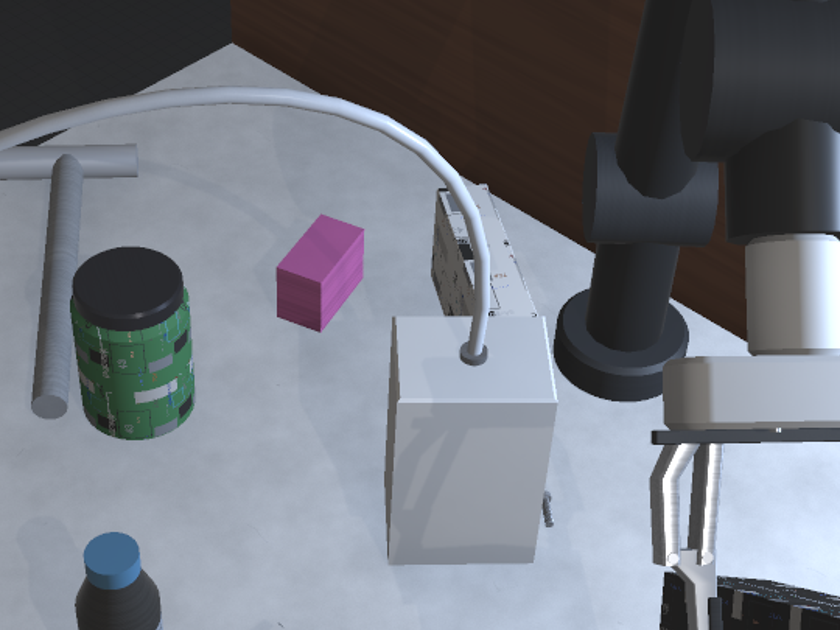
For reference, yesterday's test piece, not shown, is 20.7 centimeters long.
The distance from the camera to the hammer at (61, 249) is 125 centimeters.
